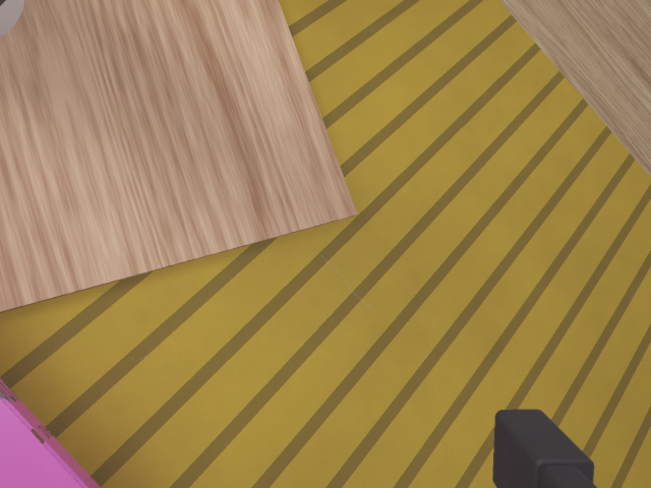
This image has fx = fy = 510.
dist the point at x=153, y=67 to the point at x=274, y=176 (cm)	7
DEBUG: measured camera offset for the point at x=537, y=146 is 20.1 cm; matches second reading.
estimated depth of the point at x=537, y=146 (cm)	20.1
